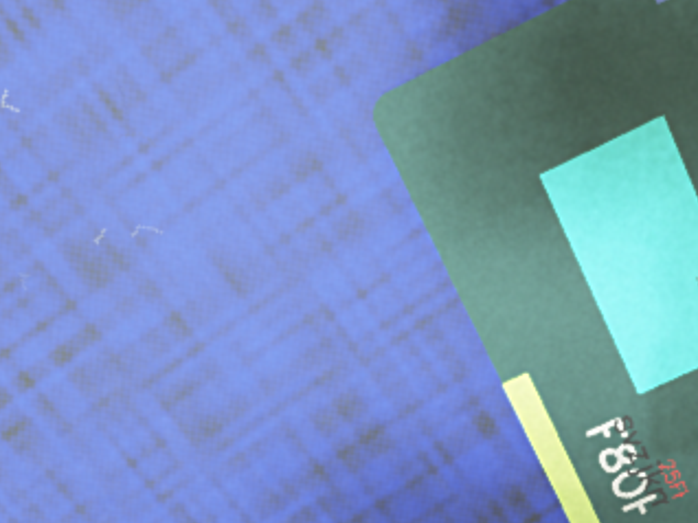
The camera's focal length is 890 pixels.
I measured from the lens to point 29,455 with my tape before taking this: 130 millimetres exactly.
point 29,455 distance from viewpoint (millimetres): 130
